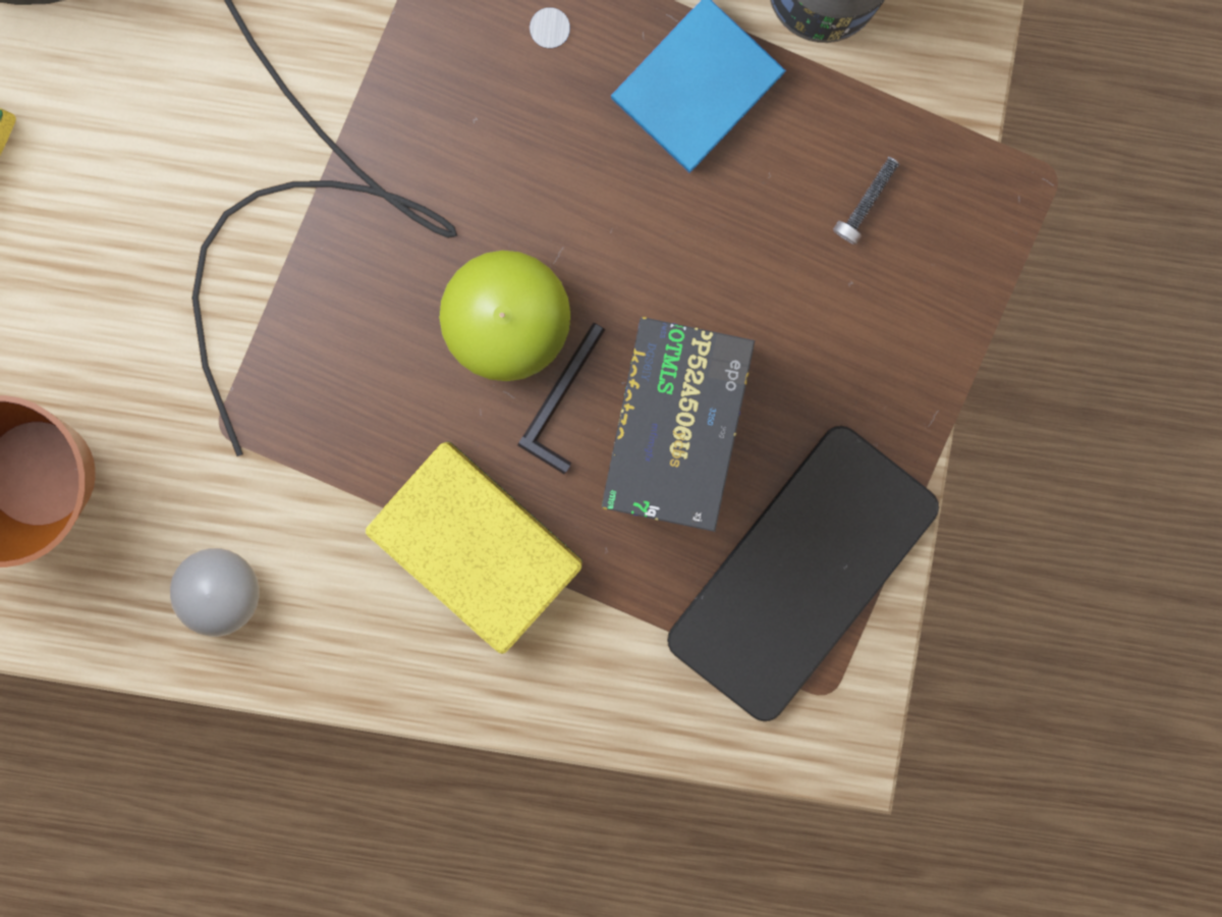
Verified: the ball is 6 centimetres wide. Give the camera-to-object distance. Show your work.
Actual size = 6.0 cm (from the question)
Opposite edges: (170, 592), (259, 592)
Size in the image = 259 - 170 = 89 px
Focal length ~ 2840 px
Distance = focal length * actual size / size in the image = 2840 * 6.0 / 89 = 191.5 cm
